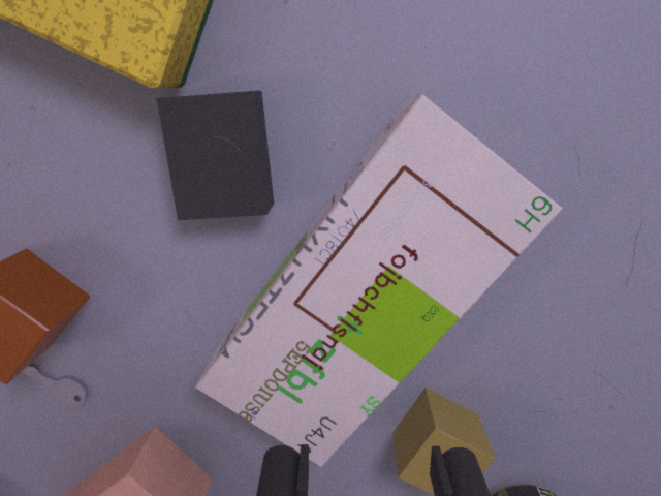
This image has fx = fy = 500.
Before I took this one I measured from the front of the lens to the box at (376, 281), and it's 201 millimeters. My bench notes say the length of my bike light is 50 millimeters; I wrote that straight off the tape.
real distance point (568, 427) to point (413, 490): 87 millimeters
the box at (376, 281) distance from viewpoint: 201 millimeters
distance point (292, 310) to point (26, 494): 205 millimeters
